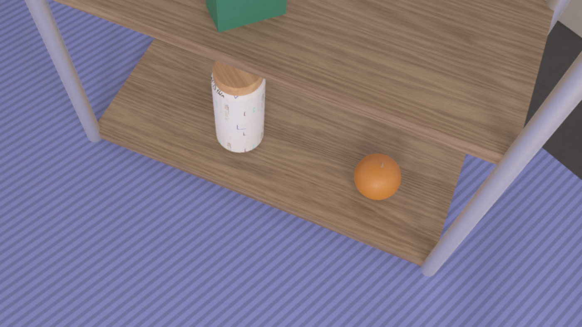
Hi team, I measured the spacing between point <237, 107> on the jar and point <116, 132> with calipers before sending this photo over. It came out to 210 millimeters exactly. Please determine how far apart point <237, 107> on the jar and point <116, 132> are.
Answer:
210 millimeters.
